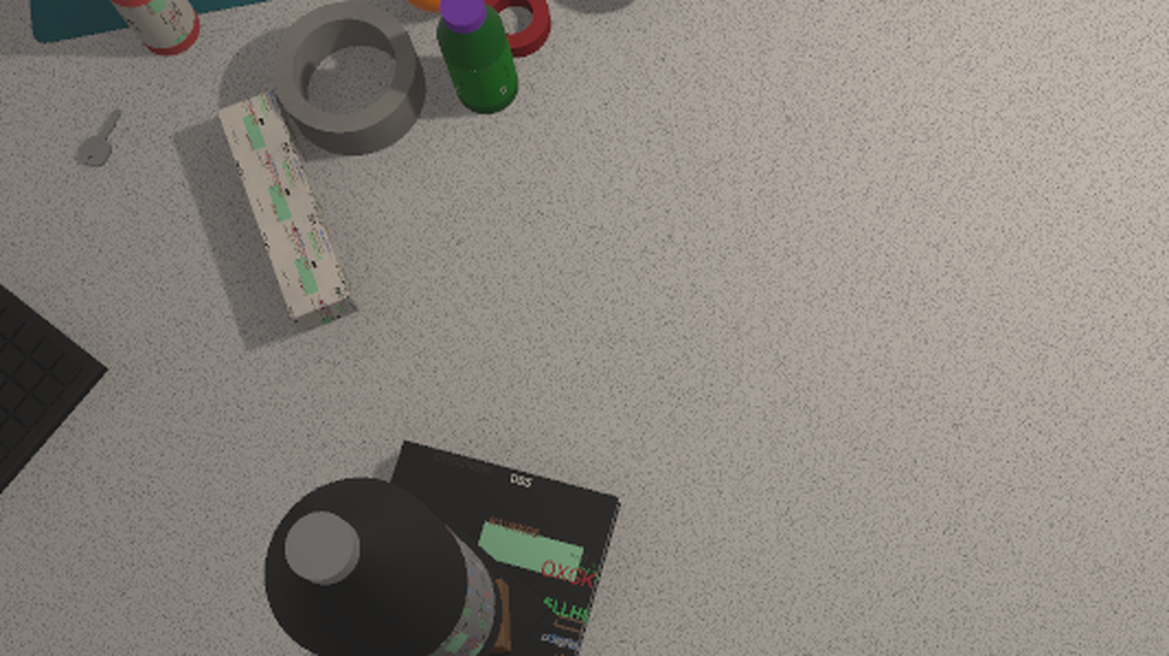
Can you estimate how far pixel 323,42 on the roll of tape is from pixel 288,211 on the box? Around 0.14 meters.
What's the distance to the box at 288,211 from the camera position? I'd say 1.22 meters.
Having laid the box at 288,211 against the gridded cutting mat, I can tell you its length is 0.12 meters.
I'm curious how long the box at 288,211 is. You said it's 0.12 meters.
